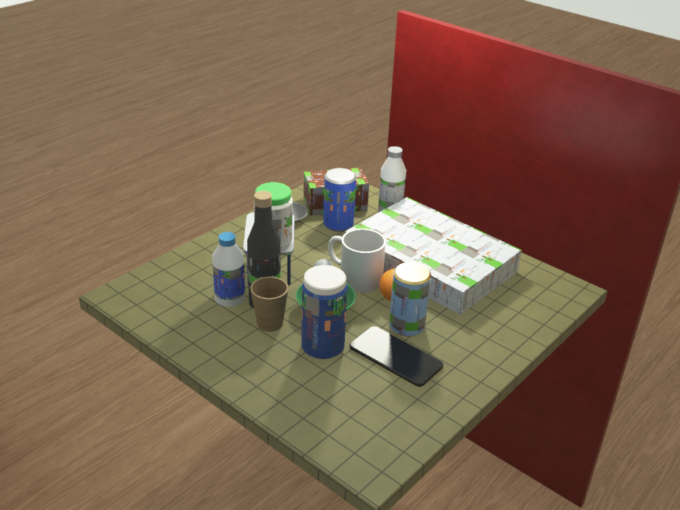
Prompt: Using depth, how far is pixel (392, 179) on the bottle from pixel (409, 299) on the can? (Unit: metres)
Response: 0.4

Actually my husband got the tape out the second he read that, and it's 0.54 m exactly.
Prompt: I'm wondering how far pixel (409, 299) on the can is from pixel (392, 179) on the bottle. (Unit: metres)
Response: 0.54

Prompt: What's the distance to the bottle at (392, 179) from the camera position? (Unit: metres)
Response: 2.35

